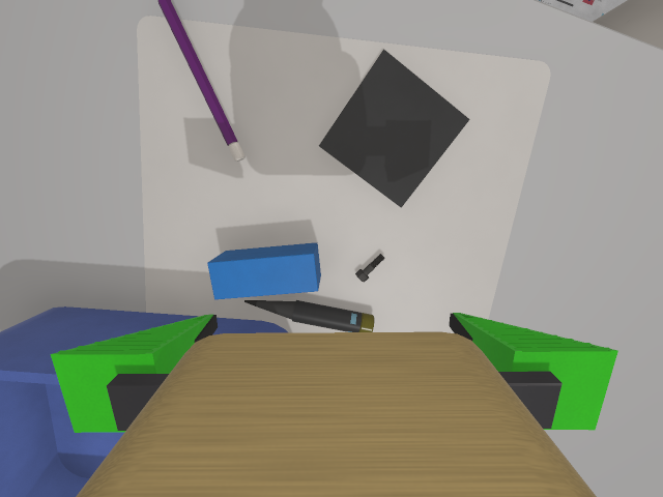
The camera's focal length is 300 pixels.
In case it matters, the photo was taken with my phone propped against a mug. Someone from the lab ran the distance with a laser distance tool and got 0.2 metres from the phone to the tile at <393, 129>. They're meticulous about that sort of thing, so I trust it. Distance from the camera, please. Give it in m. 0.2 metres
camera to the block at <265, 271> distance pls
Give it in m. about 0.194 metres
